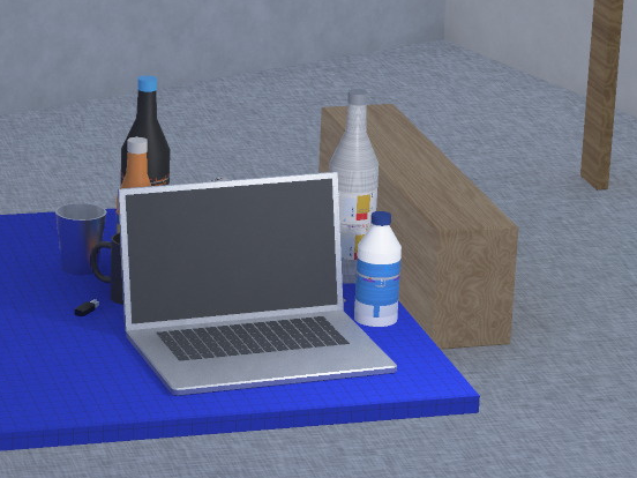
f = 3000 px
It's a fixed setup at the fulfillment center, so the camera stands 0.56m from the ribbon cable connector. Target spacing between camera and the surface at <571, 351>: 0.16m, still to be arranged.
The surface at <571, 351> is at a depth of 6.45m.
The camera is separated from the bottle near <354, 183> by 4.61m.
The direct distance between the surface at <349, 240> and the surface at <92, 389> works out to 0.59m.
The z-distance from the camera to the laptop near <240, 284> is 4.47m.
